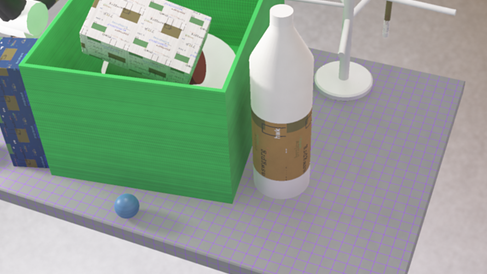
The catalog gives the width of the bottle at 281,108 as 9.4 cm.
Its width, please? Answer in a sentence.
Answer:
Width-wise, the bottle at 281,108 comes in at 9.4 cm.
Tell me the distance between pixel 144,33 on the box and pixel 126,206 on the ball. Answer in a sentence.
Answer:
Between pixel 144,33 on the box and pixel 126,206 on the ball, the distance is 28.1 cm.
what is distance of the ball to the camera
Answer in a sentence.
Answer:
In camera coordinates, the ball has a depth of 118.6 cm.
